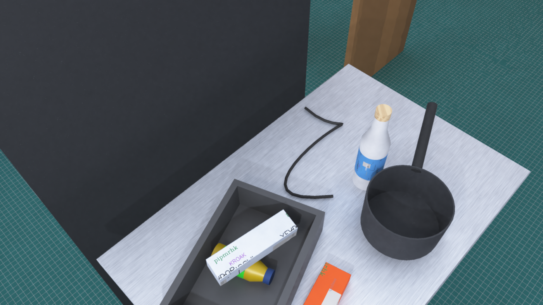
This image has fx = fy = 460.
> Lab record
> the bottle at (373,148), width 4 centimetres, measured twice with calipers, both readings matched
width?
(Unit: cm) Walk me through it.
Real size = 4.0 cm (as stated)
No estimate is needed, so the answer is 4.0 cm.
